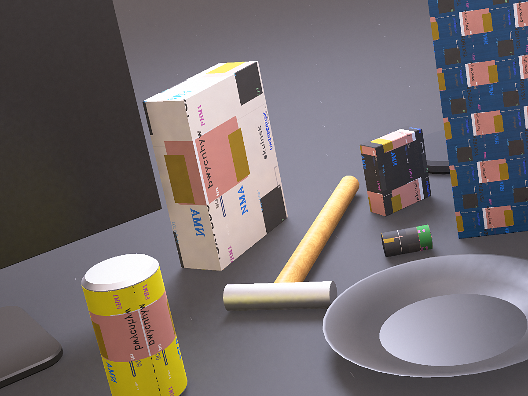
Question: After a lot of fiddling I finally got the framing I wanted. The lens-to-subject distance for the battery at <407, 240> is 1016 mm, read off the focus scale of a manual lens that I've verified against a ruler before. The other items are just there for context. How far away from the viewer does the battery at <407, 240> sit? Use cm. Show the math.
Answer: Depth: about 101.6 cm (as stated)
So the depth is 101.6 cm.
